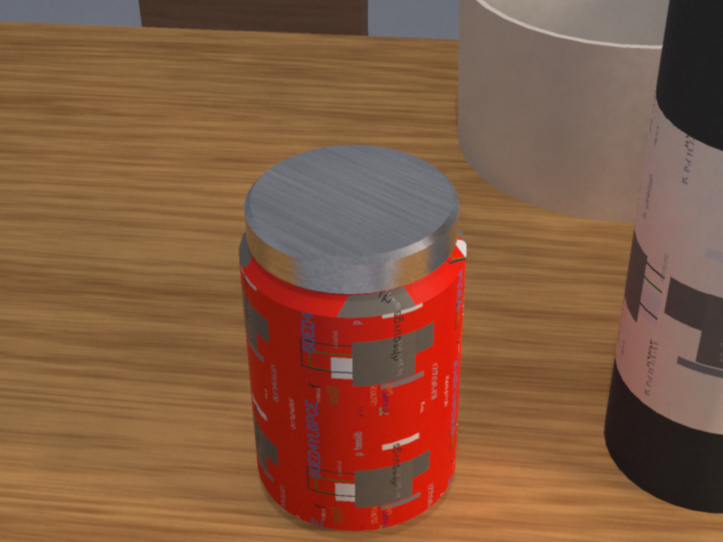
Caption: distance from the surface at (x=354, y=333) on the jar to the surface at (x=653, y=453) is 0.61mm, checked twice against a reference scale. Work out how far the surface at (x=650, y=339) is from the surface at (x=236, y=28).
approx. 1345mm
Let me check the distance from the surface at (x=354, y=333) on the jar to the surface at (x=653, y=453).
It looks closer to 136mm, so I'd double-check that 0.61mm.
